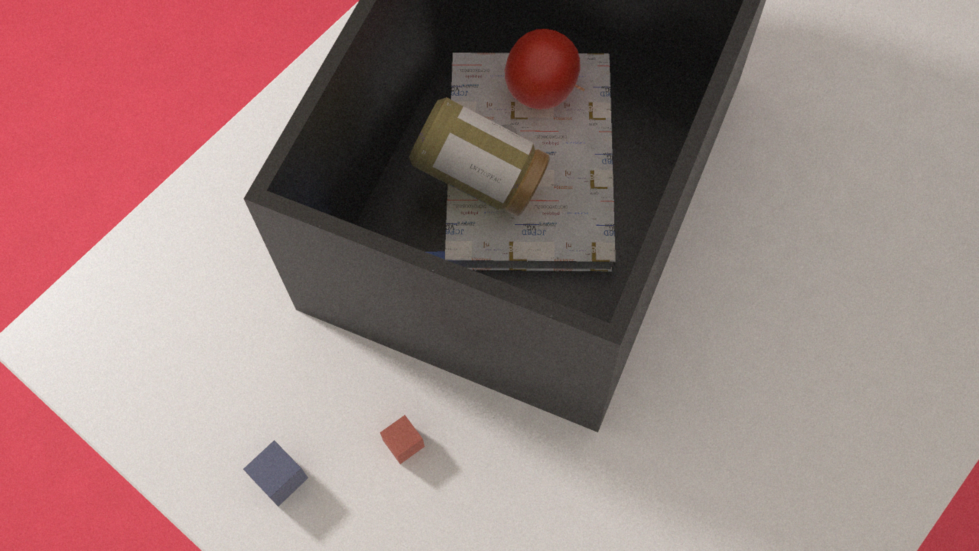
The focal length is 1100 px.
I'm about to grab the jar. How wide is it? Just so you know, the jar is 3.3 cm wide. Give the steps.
Physical span ≈ 3.3 cm, as given
So the width is 3.3 cm.
